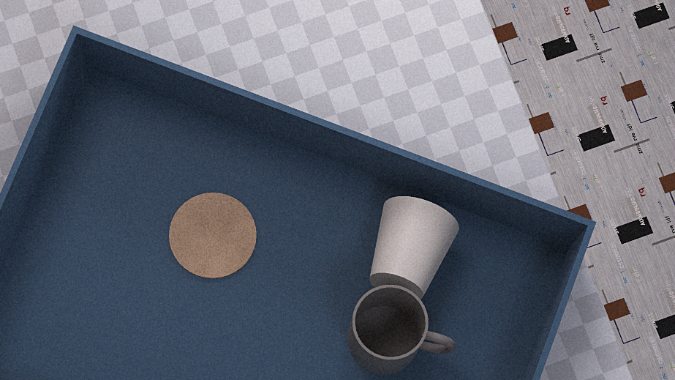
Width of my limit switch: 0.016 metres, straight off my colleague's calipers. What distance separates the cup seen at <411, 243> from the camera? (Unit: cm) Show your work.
Real size ≈ 7.5 cm
Opposite edges: (377, 237), (444, 255)
Size in the image = √((444 − 377)² + (255 − 237)²) = 69 px
Focal length ≈ 1620 px
Distance from the camera = focal length × real size / size in the image = 1620 × 7.5 / 69 = 176.1 cm
